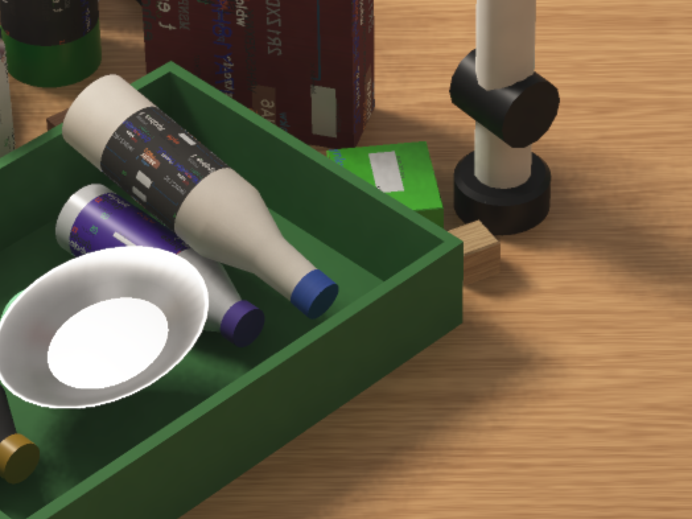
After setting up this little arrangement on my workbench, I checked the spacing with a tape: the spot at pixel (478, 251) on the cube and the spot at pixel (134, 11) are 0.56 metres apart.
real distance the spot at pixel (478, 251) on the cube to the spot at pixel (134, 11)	0.56 metres
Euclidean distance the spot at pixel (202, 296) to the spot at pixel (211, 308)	0.09 metres
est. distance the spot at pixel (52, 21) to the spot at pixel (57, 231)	0.28 metres
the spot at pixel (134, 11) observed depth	3.18 metres
